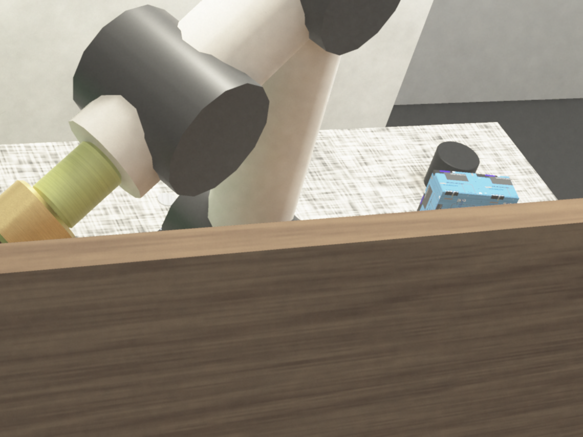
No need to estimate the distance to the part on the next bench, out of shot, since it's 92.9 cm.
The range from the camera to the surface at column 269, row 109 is 121.8 cm.
